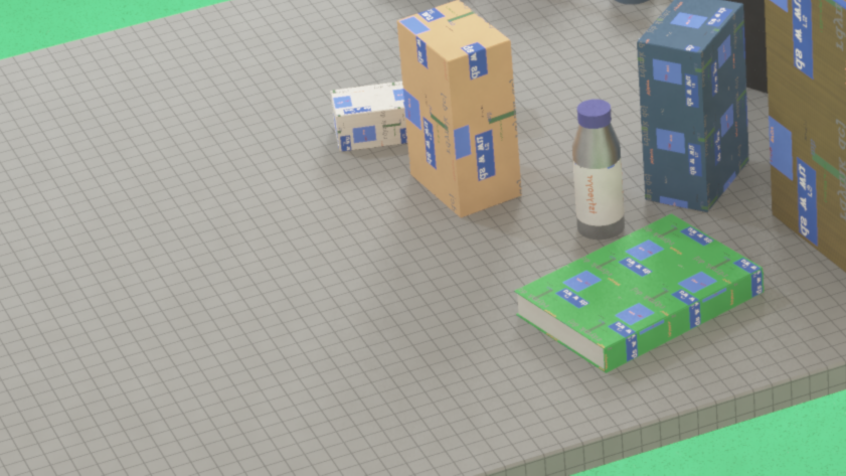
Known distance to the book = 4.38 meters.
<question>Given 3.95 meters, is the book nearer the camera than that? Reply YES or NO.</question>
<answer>NO</answer>
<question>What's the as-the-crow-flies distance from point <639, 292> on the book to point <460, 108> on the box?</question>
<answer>~0.33 meters</answer>
